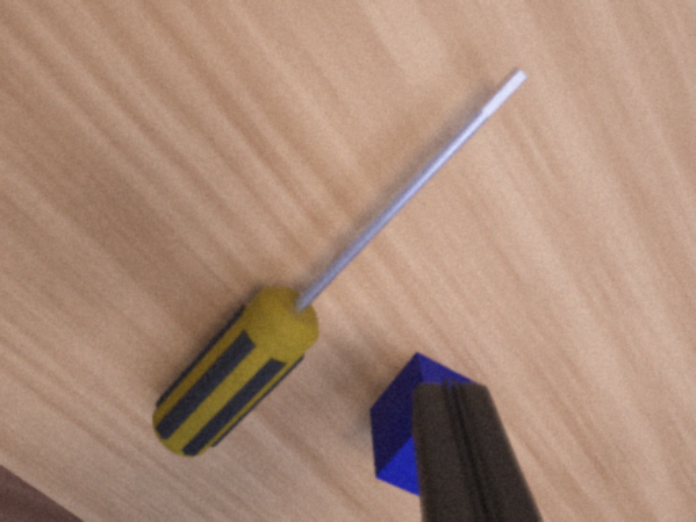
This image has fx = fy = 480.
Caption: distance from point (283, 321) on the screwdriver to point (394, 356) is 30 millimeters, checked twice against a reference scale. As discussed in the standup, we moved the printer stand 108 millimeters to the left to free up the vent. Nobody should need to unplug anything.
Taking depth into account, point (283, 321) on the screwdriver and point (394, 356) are 30 millimeters apart.
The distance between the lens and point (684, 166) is 84 millimeters.
